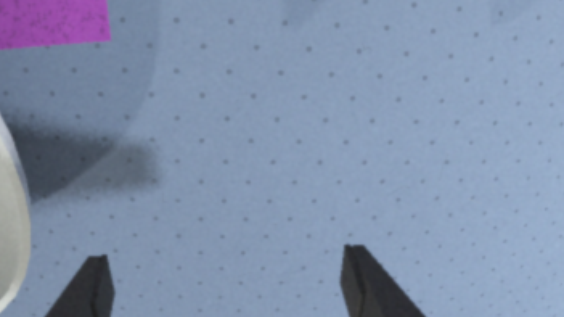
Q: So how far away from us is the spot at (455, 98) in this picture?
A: ~188 millimetres
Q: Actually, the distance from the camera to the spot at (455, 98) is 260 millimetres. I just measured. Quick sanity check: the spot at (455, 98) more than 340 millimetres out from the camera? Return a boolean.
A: false
